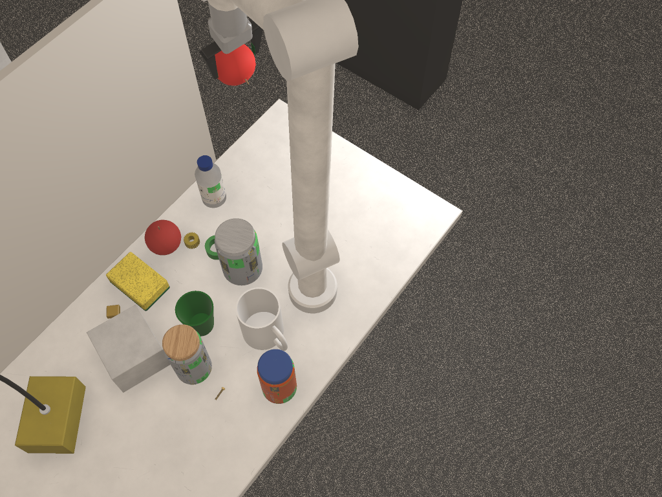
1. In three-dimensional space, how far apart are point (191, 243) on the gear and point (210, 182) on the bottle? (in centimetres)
13.1
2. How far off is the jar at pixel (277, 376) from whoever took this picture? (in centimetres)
120.5
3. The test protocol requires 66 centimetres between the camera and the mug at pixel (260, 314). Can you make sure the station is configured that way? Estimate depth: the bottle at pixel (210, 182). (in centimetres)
142.9
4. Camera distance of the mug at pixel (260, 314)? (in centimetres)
139.2
